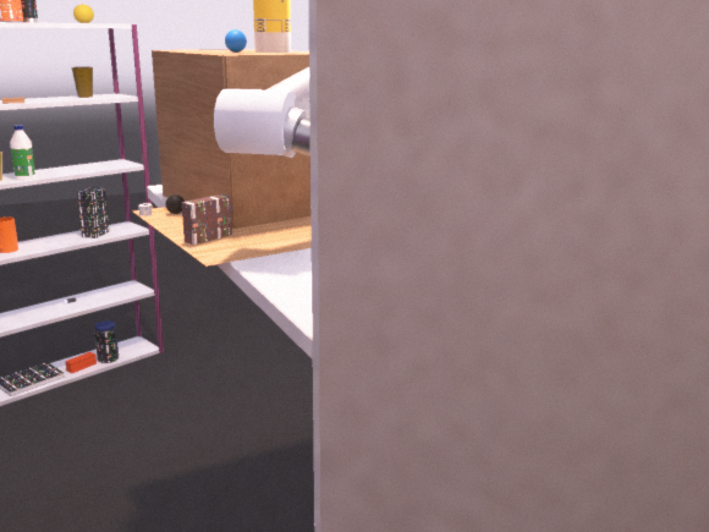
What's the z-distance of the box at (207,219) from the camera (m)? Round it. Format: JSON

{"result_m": 1.3}

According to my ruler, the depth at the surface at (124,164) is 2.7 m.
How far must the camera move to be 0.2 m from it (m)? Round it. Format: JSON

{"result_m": 2.5}

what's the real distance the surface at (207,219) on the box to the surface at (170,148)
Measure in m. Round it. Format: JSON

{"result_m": 0.3}

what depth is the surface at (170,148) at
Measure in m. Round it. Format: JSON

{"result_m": 1.5}

